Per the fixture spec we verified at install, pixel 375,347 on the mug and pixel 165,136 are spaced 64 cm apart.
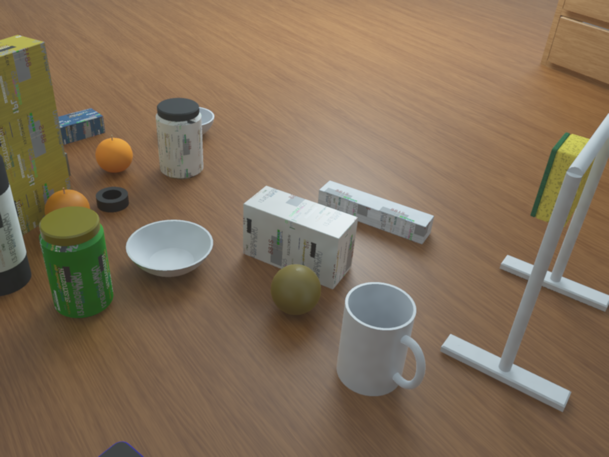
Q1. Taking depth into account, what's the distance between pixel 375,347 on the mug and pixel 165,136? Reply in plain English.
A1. I get 64 cm.

